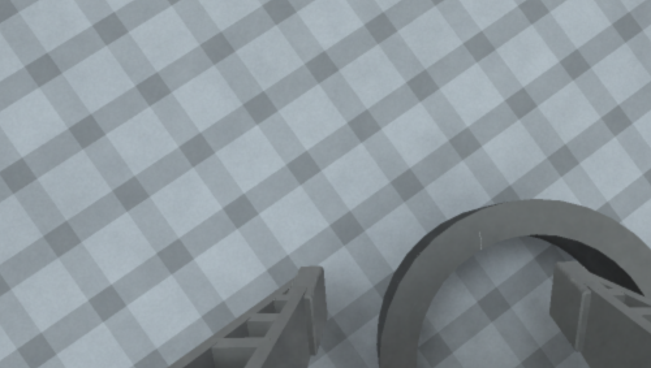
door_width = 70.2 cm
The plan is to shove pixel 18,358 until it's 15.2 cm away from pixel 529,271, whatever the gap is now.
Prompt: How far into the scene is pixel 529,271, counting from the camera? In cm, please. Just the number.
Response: 12.5

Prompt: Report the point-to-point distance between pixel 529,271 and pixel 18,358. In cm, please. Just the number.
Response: 17.7

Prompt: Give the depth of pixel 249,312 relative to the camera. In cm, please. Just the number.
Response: 8.8

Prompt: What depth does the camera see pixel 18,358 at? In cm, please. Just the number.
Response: 14.2

